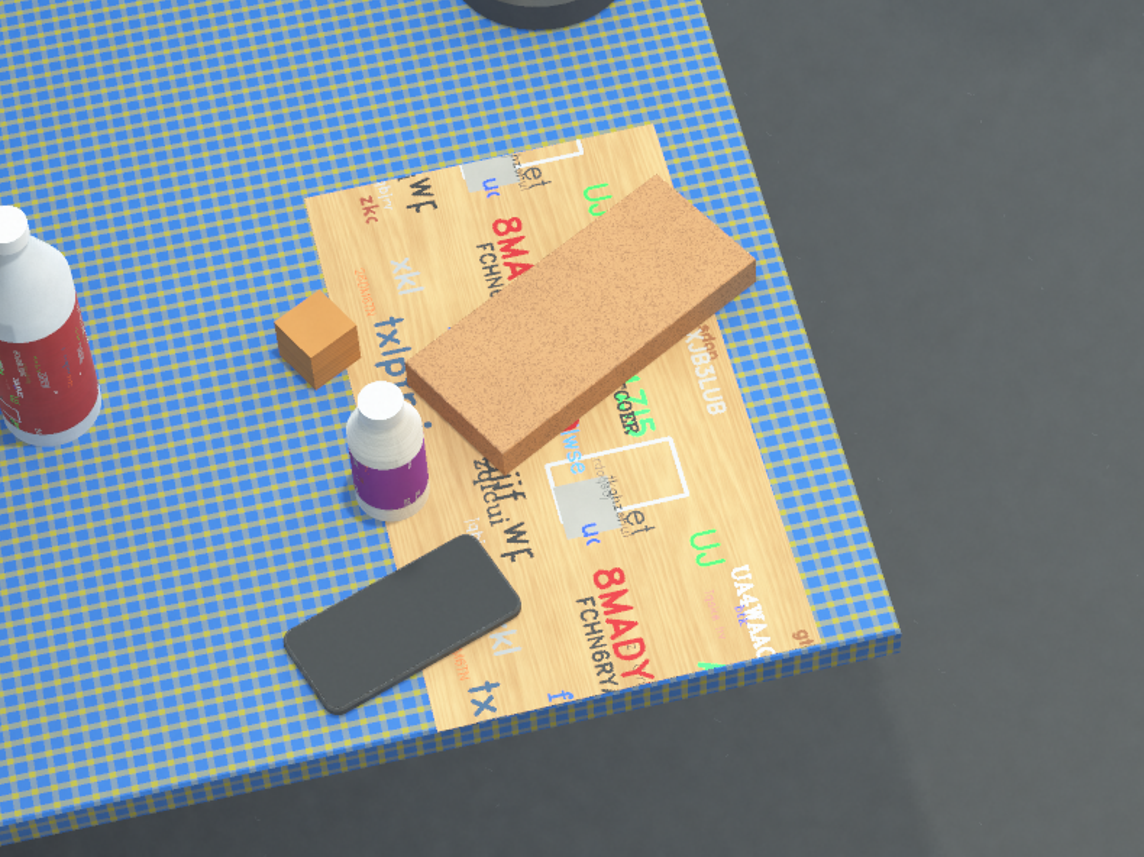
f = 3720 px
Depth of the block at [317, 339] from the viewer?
Roughly 2.53 meters
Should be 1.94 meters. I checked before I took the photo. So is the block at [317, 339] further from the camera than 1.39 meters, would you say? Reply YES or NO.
YES
